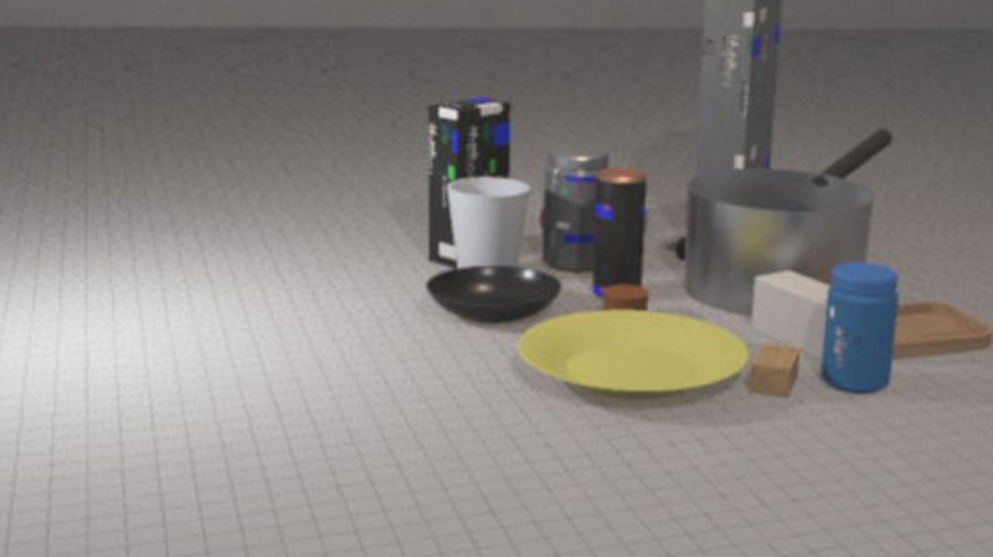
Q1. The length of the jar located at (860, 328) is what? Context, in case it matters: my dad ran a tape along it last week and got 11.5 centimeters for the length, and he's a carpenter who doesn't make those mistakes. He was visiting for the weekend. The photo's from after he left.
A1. 11.5 centimeters end to end.

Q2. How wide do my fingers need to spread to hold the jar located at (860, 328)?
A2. 6 centimeters wide.

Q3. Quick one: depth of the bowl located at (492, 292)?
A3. 139 centimeters.

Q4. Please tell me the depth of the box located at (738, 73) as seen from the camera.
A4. That's 150.9 centimeters.

